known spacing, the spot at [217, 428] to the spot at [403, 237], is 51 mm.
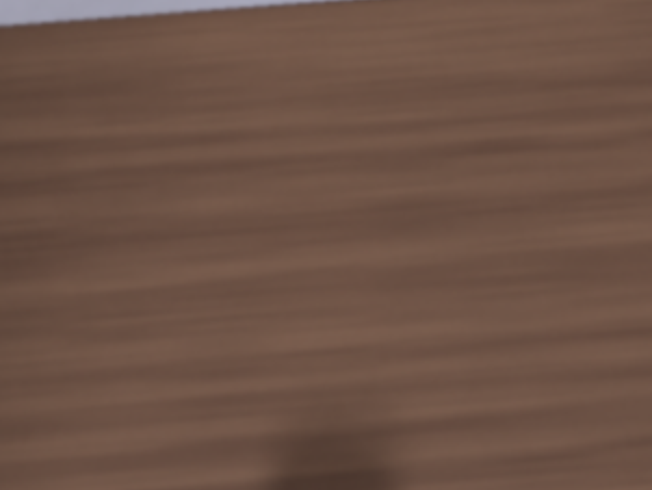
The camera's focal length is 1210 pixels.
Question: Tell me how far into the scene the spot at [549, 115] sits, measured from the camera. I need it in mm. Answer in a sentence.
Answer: The distance between the lens and the spot at [549, 115] is 245 mm.

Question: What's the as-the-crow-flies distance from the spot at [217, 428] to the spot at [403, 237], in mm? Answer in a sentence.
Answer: The Euclidean distance from the spot at [217, 428] to the spot at [403, 237] measures 51 mm.

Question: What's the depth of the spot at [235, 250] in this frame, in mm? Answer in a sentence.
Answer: The camera sees the spot at [235, 250] at a depth of 236 mm.

